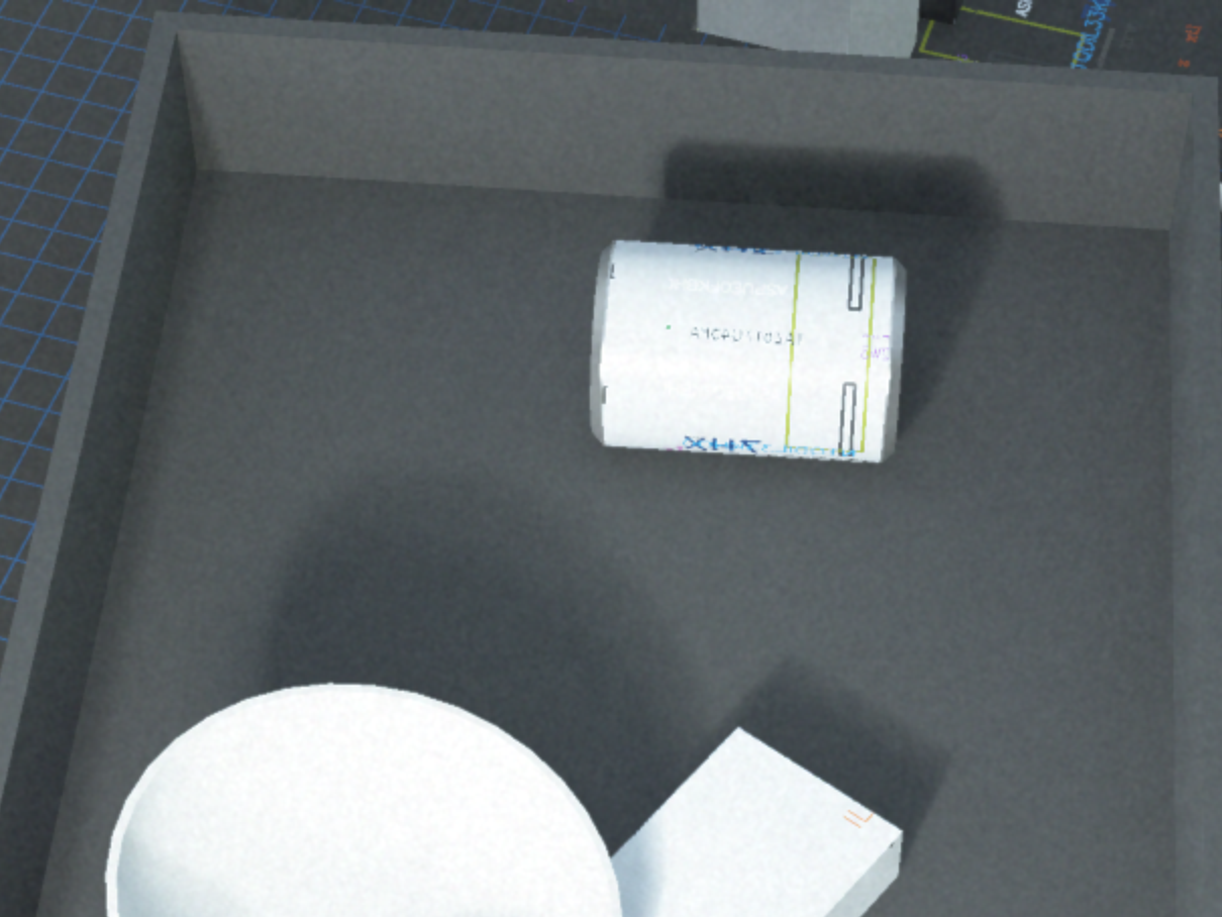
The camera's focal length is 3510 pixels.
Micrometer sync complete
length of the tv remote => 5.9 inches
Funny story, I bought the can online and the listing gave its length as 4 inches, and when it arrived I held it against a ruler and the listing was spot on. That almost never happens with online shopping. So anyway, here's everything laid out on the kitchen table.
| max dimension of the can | 4 inches |
